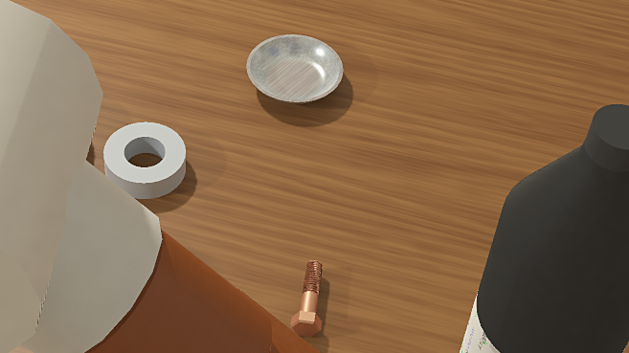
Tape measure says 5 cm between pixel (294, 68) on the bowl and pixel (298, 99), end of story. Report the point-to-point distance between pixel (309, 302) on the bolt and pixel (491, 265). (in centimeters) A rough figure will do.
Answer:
22 cm
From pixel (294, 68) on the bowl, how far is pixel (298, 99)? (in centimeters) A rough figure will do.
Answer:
5 cm
